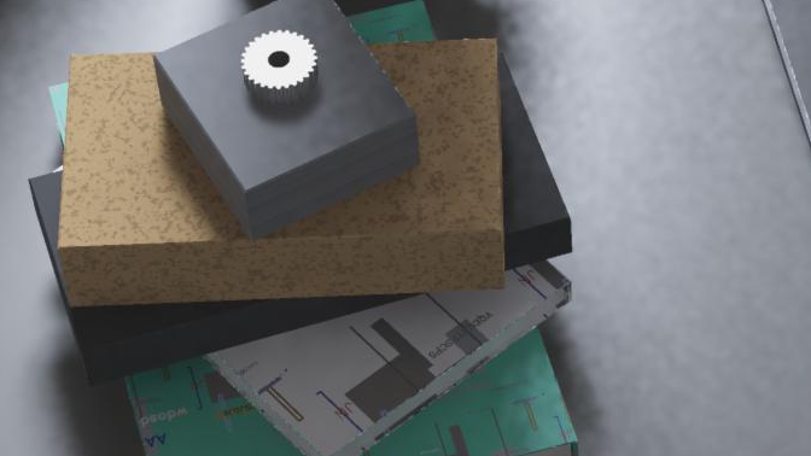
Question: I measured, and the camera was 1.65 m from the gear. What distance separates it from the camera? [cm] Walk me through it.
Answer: Distance from the camera = 165.0 cm (from the question)
There's nothing to calculate: the depth is 165.0 cm.
